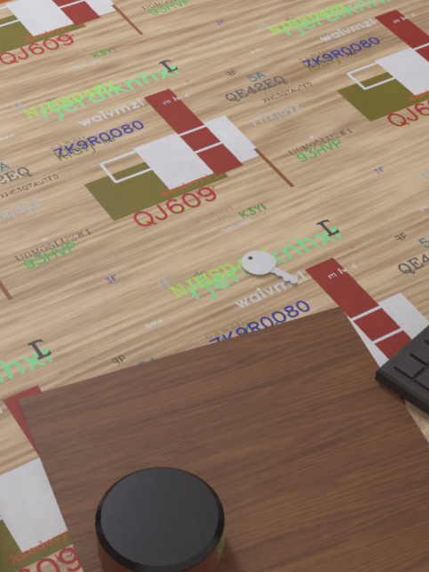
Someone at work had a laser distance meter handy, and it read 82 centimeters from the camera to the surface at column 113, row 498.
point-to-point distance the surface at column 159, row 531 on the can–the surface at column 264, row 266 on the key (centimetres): 30
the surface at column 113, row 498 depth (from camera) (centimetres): 82
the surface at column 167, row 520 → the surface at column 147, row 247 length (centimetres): 30
